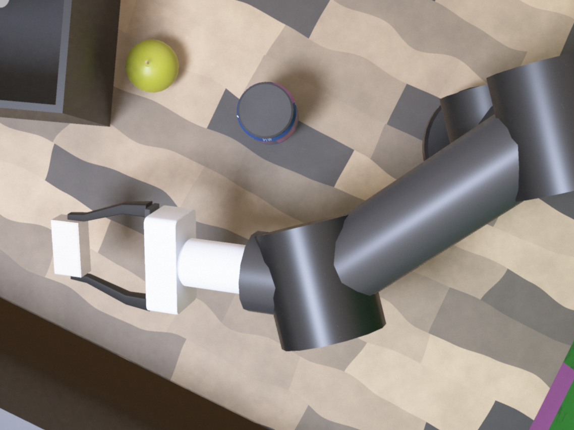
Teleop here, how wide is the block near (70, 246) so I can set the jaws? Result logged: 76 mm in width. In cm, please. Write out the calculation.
Physical size = 7.6 cm (your figure)
So the width is 7.6 cm.
